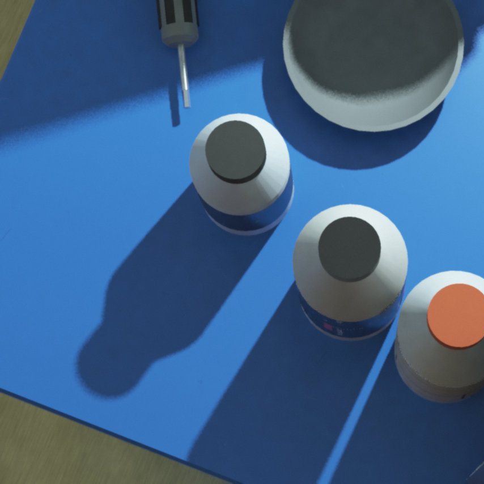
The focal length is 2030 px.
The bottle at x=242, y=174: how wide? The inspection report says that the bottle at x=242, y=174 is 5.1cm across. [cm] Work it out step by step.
Real size = 5.1 cm (given)
No estimate is needed, so the answer is 5.1 cm.
